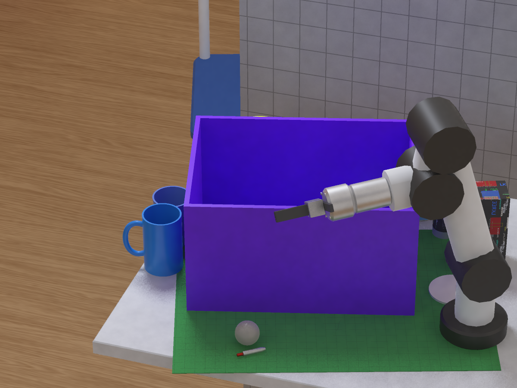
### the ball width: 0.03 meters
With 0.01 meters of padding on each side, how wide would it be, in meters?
0.05 meters

